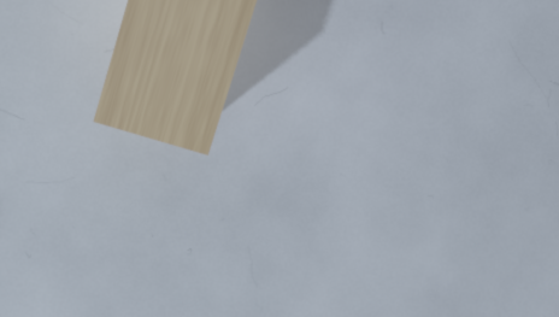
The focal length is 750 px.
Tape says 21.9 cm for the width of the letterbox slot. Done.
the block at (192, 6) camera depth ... 19.7 cm
